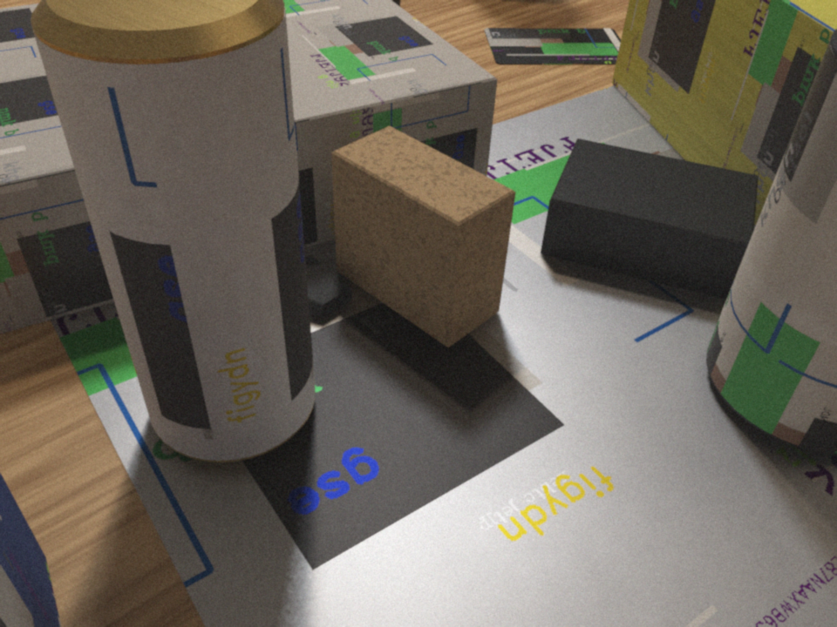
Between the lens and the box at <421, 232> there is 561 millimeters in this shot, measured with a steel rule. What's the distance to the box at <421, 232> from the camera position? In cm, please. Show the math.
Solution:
Depth = 56.1 cm (given)
There's nothing to calculate: the depth is 56.1 cm.
